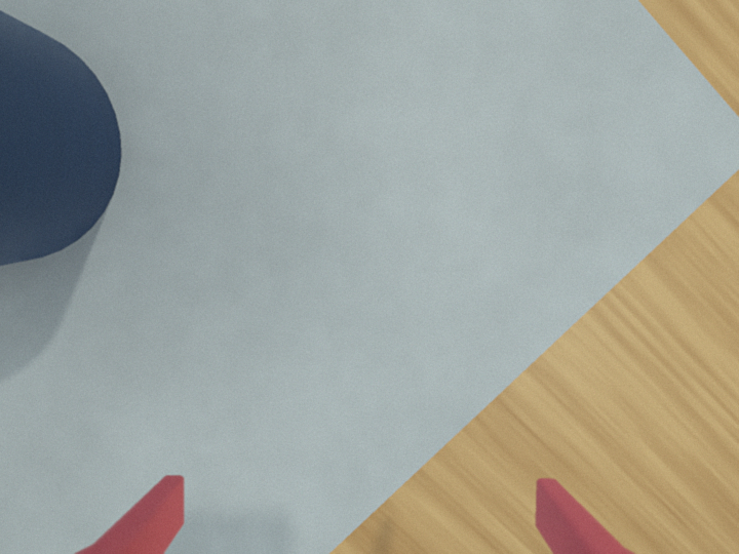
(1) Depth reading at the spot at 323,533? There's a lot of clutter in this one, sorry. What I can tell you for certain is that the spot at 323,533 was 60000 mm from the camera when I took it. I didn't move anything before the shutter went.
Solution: Roughly 253 mm. The 60000 mm figure must have the wrong number or unit.
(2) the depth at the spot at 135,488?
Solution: 248 mm.
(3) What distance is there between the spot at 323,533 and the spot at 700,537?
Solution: 161 mm.
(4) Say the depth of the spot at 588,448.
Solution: 252 mm.
